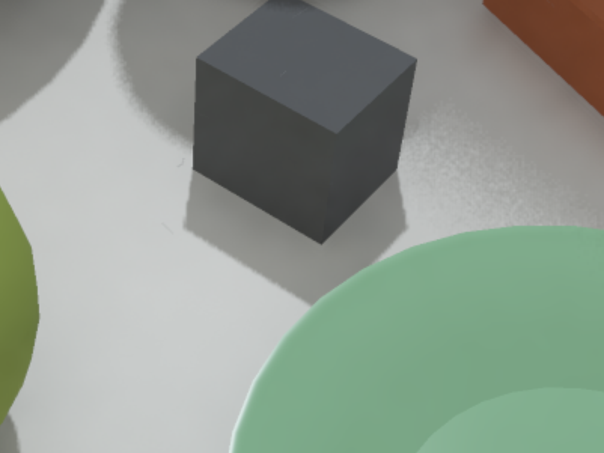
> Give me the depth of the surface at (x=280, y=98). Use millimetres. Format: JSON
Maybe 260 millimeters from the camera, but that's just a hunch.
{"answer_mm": 309}
